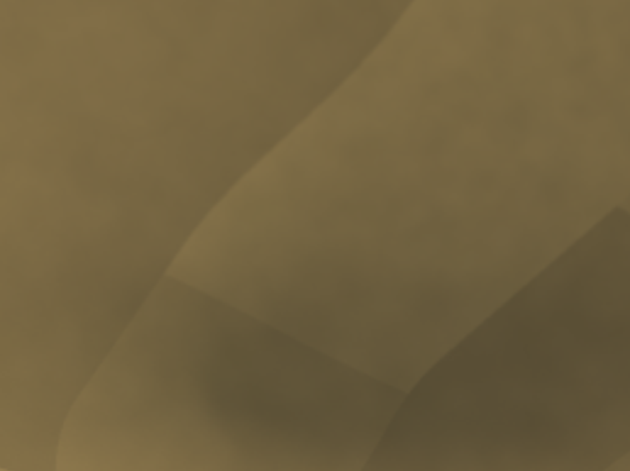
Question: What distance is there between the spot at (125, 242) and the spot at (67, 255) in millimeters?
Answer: Approximately 8 mm

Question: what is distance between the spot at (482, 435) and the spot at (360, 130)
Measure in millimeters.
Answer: Approximately 55 mm

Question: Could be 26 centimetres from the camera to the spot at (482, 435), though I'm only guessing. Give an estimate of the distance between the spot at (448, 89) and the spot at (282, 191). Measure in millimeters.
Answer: Approximately 21 mm

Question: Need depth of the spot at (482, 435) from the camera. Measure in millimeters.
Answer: Approximately 129 mm

